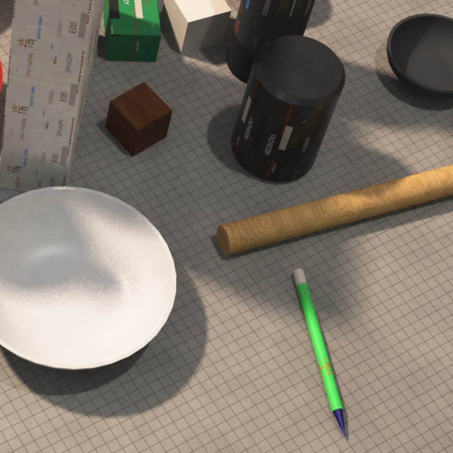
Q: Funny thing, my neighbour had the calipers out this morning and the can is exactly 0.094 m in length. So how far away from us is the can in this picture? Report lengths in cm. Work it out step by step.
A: Real size ~ 9.4 cm (from the question)
Edge pixels: (258, 177), (312, 38)
Apparent size = sqrt((312 - 258)**2 + (177 - 38)**2) = 149 px
Focal length ~ 1440 px
Distance = focal length * real size / apparent size = 1440 * 9.4 / 149 = 90.8 cm
